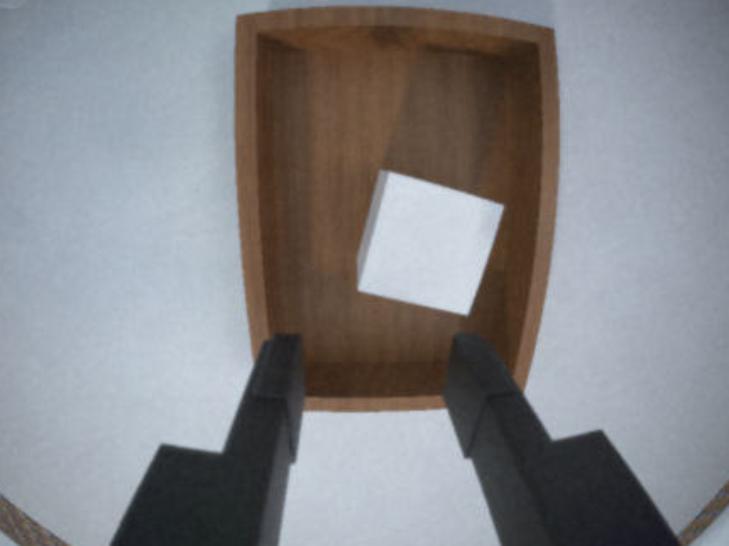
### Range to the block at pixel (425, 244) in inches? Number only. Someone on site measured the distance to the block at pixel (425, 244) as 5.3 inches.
5.3

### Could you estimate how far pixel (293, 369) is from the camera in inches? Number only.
3.6

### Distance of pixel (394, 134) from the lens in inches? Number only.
6.5

